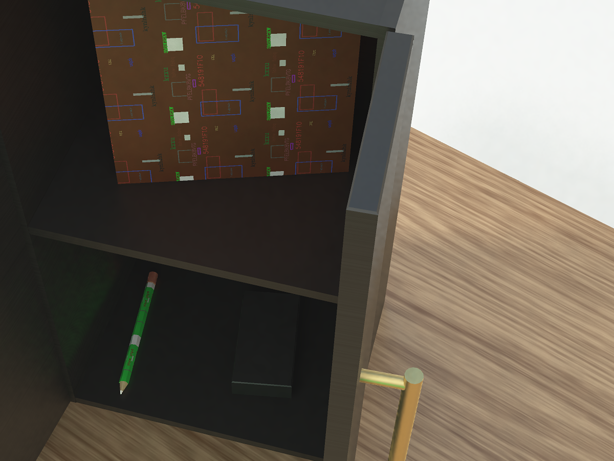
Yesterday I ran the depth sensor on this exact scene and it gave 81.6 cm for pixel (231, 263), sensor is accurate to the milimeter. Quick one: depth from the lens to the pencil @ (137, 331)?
107.6 cm from the camera.
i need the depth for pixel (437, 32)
Depth: 254.1 cm.
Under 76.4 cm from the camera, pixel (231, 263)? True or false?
false
